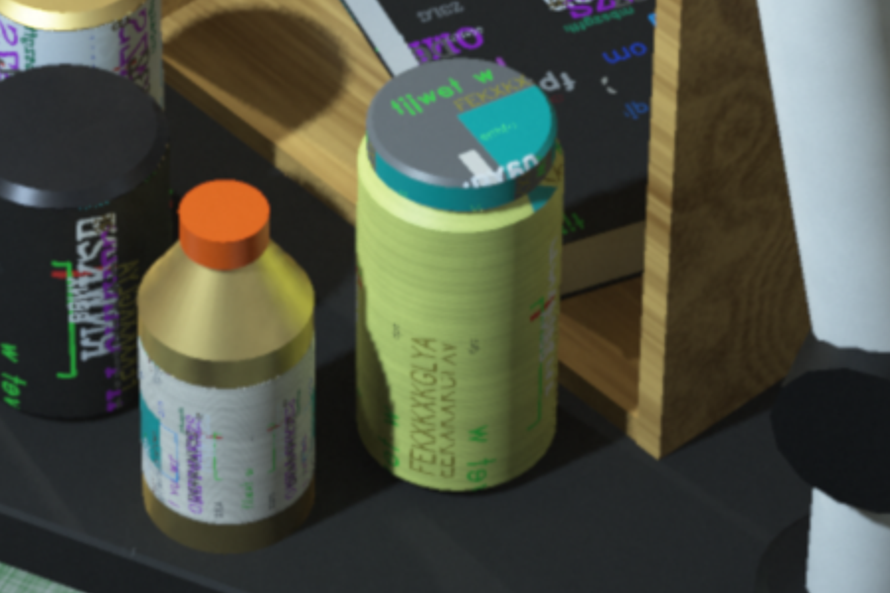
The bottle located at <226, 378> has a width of 0.06 meters.
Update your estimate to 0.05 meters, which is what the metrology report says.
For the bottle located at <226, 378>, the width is 0.05 meters.
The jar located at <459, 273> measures 0.06 meters across.
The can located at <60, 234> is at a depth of 1.78 meters.
